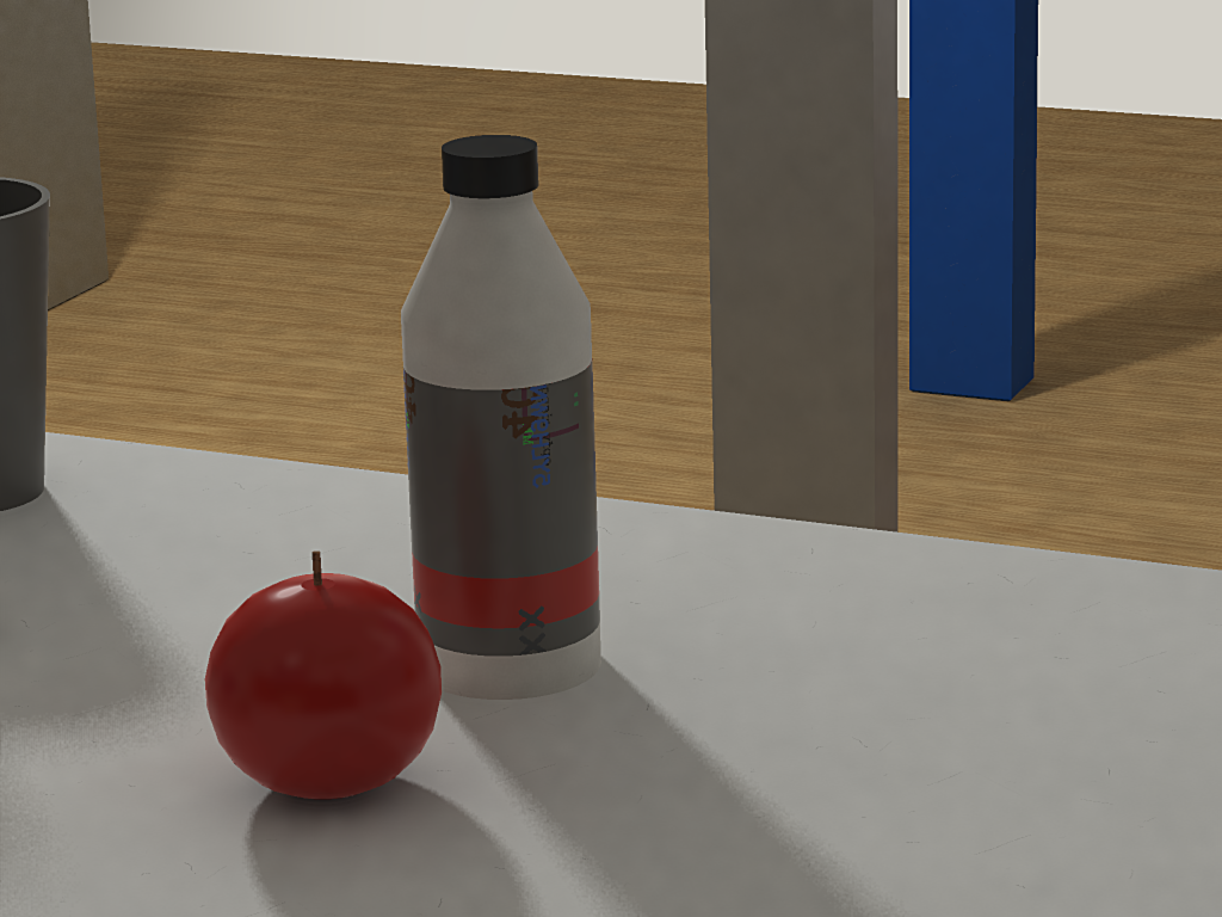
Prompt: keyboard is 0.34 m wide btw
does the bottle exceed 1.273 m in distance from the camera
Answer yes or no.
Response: no

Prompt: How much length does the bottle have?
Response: approx. 0.18 m

